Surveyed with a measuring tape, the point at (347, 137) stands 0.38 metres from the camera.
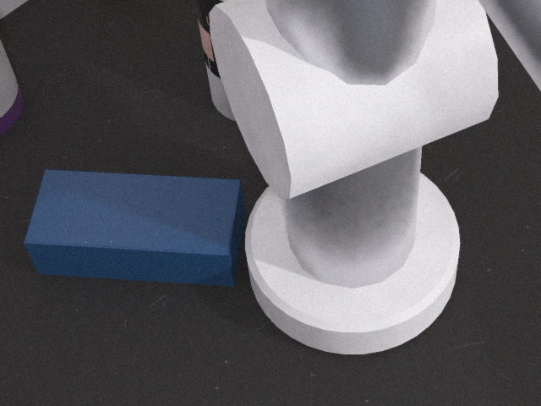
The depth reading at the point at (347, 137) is 0.38 metres.
